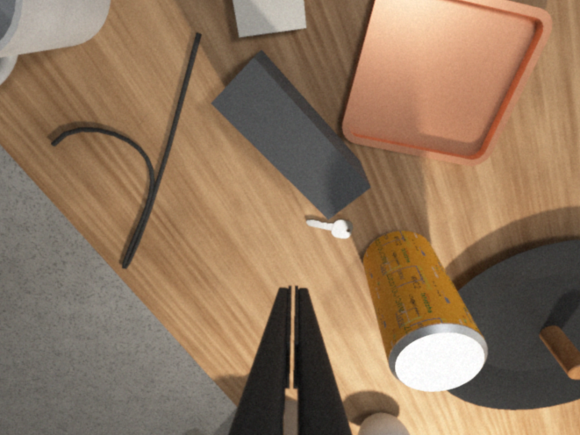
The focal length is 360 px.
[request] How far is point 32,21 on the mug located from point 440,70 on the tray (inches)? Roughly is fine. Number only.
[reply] 10
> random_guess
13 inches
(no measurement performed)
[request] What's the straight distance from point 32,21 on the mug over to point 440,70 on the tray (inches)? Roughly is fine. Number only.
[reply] 10
